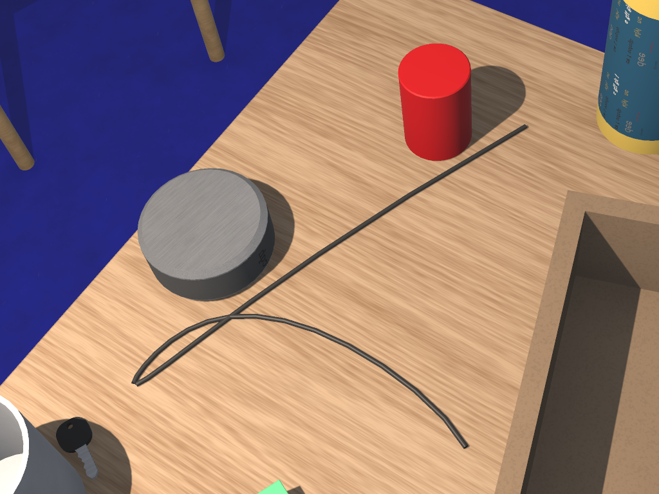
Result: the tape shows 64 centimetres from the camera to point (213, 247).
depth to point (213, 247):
64 centimetres.
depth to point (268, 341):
64 centimetres.
